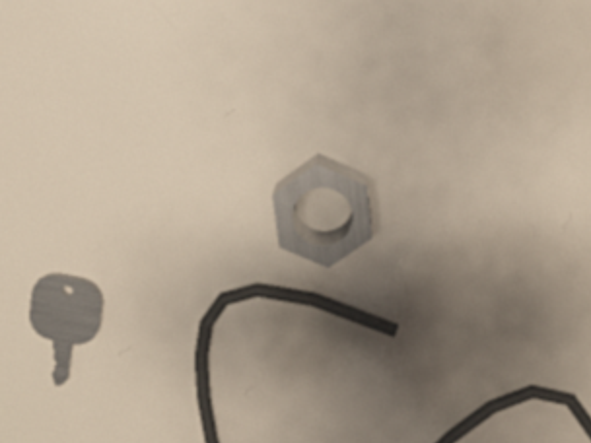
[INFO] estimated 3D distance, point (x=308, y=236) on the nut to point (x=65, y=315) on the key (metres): 0.097
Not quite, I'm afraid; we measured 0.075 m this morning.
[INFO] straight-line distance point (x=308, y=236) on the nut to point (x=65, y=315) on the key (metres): 0.075
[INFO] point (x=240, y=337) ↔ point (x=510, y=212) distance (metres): 0.085
